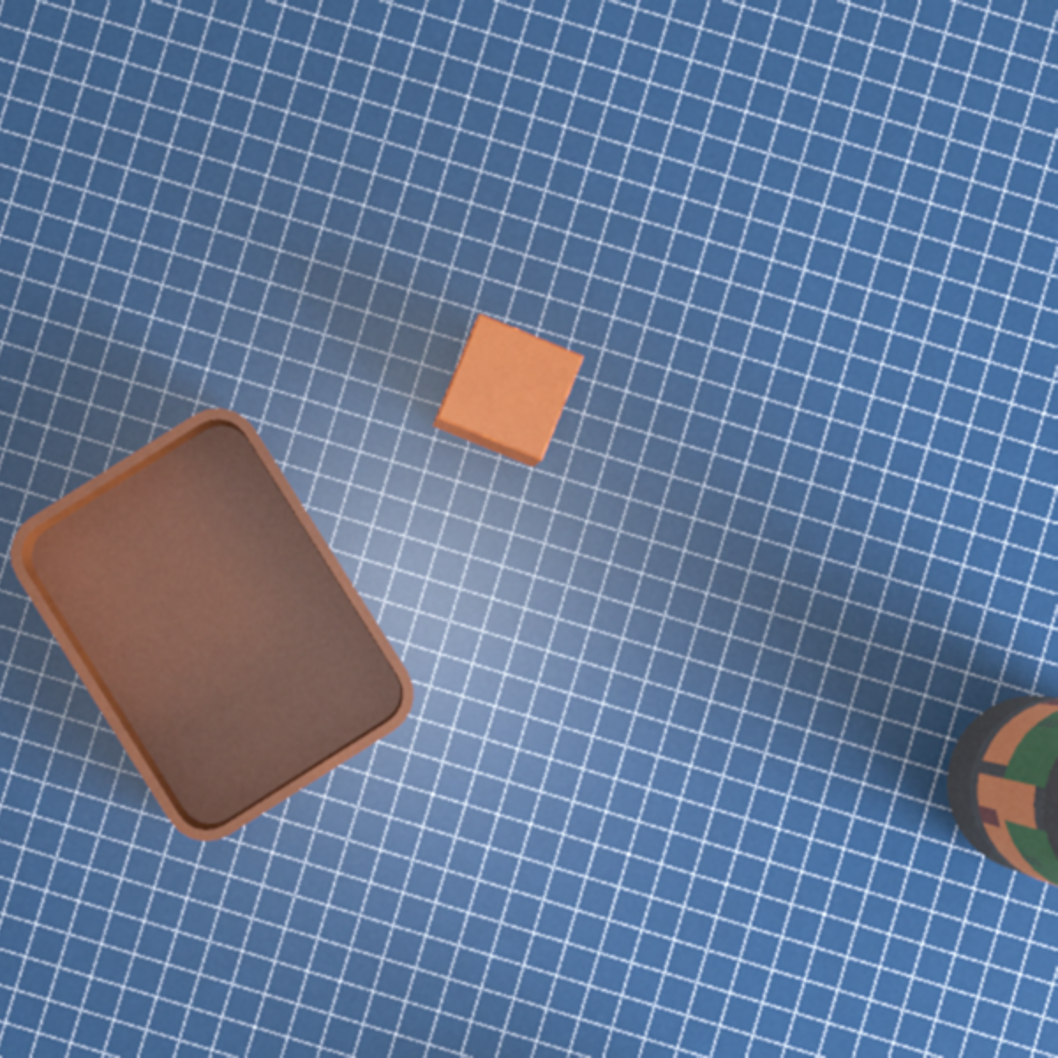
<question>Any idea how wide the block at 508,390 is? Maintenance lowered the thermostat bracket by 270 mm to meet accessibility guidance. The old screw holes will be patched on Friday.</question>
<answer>The span of the block at 508,390 from edge to edge is 47 mm.</answer>
